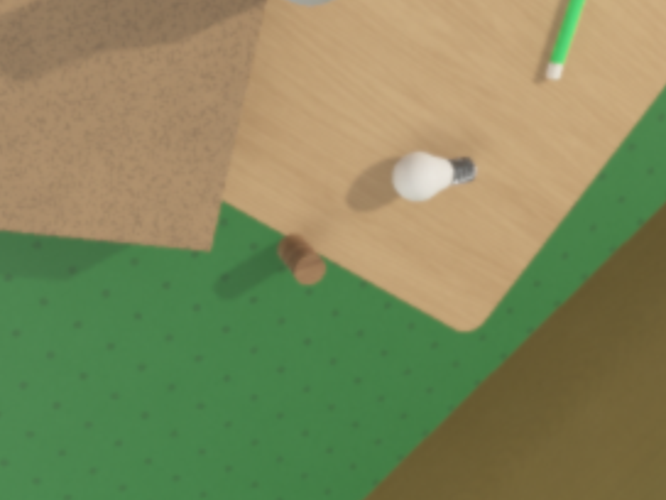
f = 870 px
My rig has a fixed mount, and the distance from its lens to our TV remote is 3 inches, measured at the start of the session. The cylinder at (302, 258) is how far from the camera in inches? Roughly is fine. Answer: Along the camera's viewing axis, the cylinder at (302, 258) is 21 inches out.
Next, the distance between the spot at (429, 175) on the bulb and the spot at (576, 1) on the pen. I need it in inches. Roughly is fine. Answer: A string stretched from the spot at (429, 175) on the bulb to the spot at (576, 1) on the pen would measure 5 inches.
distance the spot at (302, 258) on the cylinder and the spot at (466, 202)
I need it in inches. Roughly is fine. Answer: The Euclidean distance from the spot at (302, 258) on the cylinder to the spot at (466, 202) measures 5 inches.
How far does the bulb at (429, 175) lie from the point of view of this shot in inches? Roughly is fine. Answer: The depth of the bulb at (429, 175) is 21 inches.
